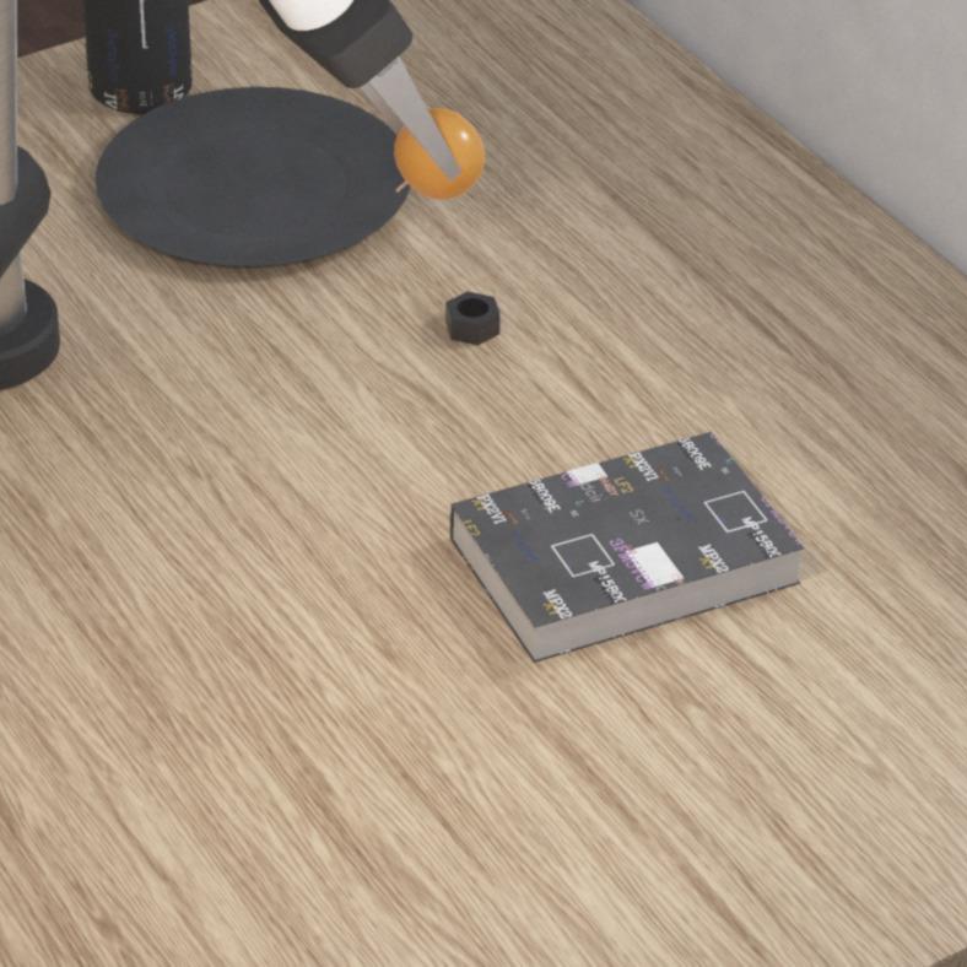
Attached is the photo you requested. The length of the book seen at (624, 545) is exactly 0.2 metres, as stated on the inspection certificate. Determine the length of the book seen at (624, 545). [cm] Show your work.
Physical size = 20.0 cm (from the question)
There's nothing to calculate: the length is 20.0 cm.
